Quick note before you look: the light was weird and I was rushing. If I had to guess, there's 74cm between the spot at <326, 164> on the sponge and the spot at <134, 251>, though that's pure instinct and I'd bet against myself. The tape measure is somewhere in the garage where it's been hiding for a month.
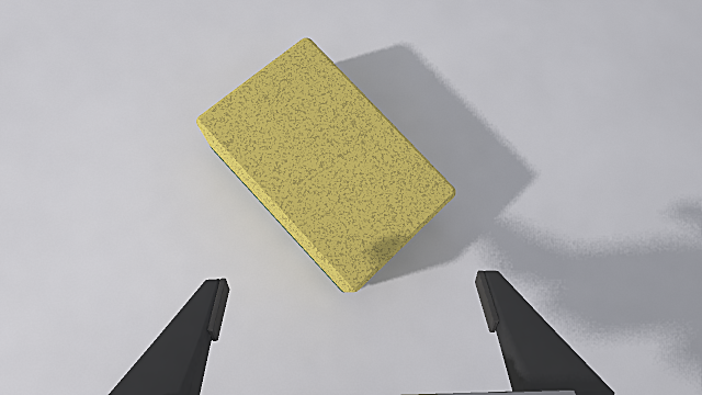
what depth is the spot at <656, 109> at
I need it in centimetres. 26.6cm
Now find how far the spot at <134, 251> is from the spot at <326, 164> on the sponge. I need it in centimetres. 10.6cm
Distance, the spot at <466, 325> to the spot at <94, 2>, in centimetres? 26.9cm
